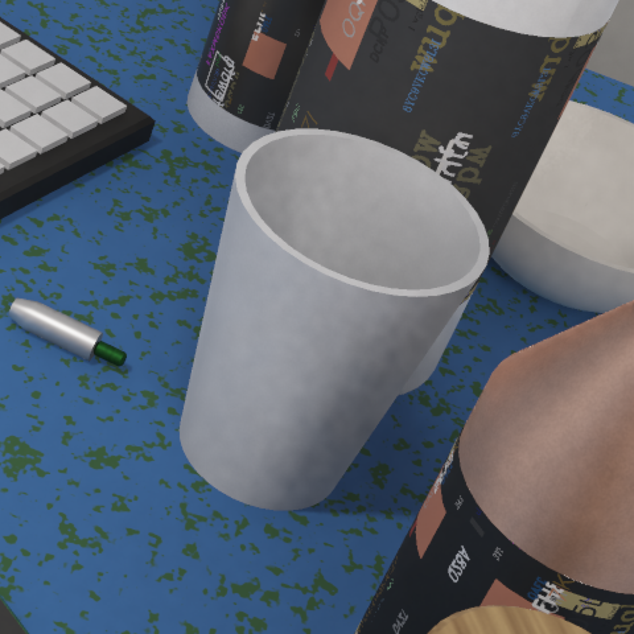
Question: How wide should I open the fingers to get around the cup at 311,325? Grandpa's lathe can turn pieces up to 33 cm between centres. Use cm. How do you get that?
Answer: Distance from the camera ≈ 53.0 cm
Endpoints: (217, 255), (404, 384)
Apparent size = √((404 − 217)² + (384 − 255)²) = 227 px
Focal length ≈ 1720 px
Real size = distance from the camera × apparent size ÷ focal length = 53.0 × 227 ÷ 1720 = 7.0 cm
